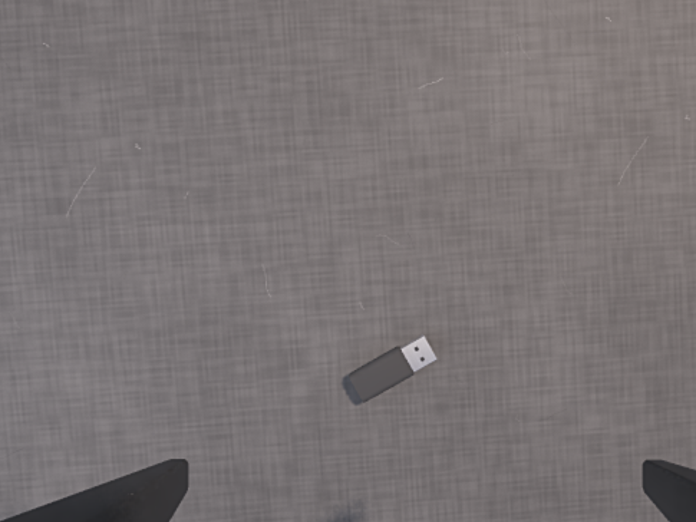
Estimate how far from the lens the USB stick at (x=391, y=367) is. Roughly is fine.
approximately 9 inches
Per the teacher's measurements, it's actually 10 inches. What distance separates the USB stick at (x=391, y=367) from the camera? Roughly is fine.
10 inches
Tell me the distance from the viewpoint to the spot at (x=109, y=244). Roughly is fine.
approximately 10 inches
